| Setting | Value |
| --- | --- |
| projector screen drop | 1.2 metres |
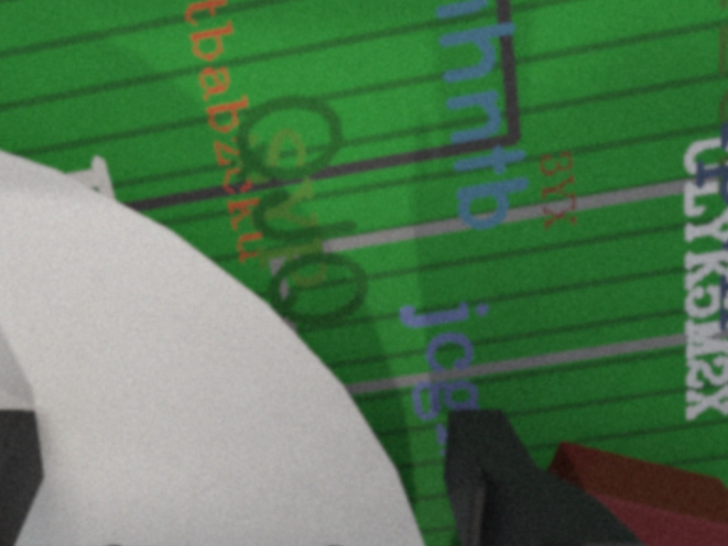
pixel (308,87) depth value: 0.156 metres
